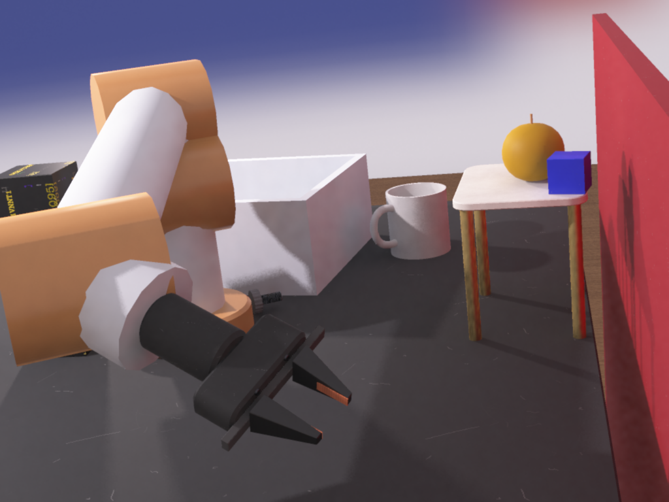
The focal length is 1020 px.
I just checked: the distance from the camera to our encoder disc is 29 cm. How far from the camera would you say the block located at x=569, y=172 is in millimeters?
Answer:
978 millimetres
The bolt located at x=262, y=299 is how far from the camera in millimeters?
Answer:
1197 millimetres
